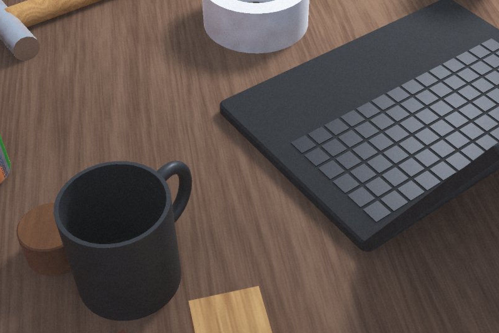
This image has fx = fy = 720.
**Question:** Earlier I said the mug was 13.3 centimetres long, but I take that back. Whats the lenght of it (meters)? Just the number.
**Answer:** 0.113

